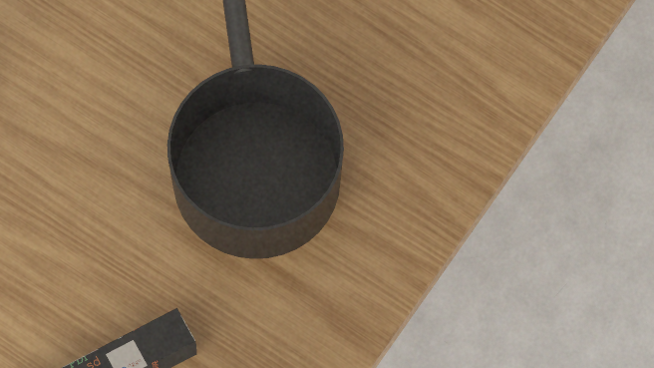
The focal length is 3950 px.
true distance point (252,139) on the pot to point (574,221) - 1.01m
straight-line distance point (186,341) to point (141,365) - 0.05m
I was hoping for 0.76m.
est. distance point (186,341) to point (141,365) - 0.05m
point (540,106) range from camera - 3.91m
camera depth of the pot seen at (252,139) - 3.89m
